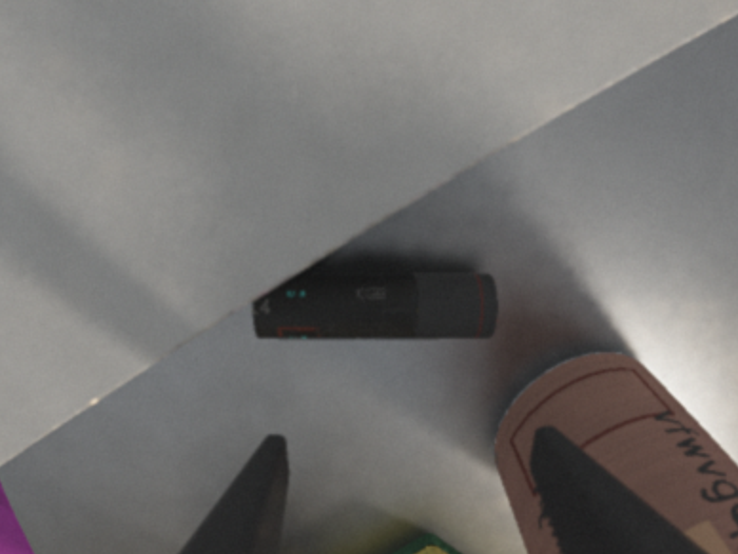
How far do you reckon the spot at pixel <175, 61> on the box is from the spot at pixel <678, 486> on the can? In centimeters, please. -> 13.4 centimeters
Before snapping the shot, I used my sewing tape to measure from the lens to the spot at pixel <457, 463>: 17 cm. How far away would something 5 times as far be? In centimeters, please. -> 85 centimeters
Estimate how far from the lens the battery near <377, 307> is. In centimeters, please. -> 12.9 centimeters
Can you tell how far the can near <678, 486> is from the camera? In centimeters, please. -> 9.3 centimeters
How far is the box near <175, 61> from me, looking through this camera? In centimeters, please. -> 7.8 centimeters
